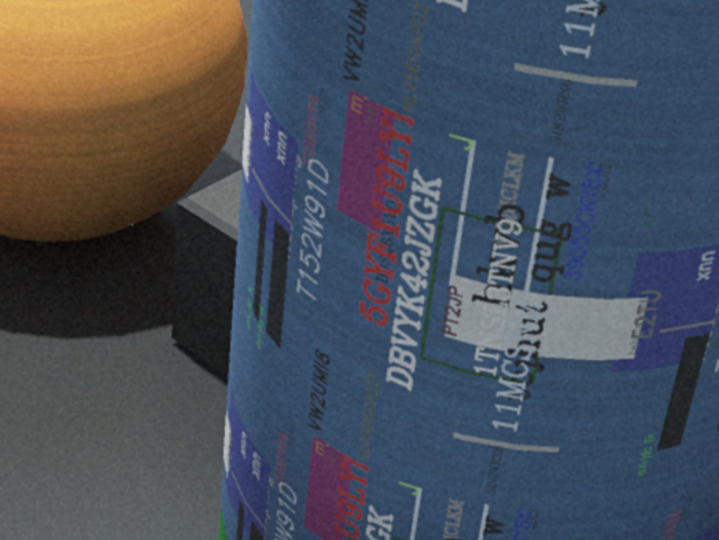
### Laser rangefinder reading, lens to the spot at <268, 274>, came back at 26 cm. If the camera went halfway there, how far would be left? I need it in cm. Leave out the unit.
13

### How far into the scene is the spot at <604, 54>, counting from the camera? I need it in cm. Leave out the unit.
21

